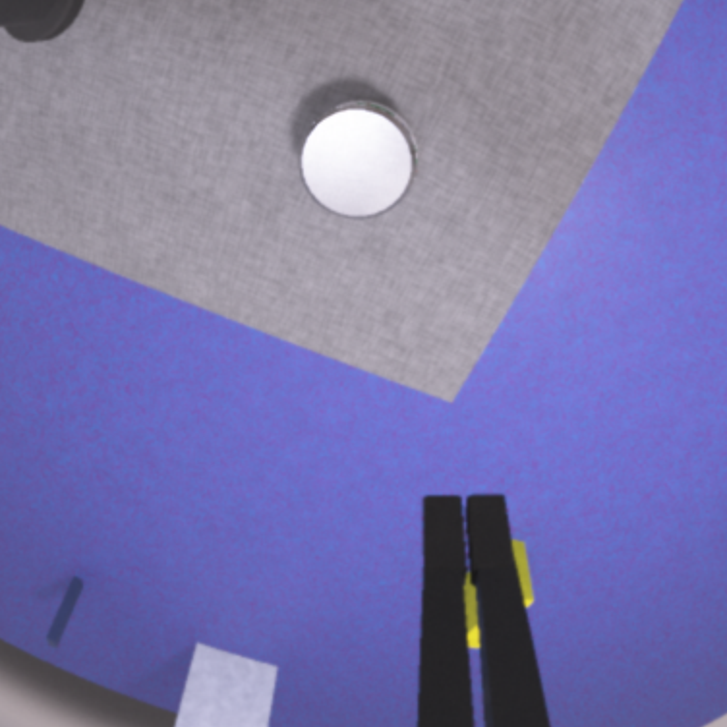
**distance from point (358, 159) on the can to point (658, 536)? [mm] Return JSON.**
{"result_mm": 2029}

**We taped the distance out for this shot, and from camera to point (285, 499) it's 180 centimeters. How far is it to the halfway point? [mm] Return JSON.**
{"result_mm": 900}

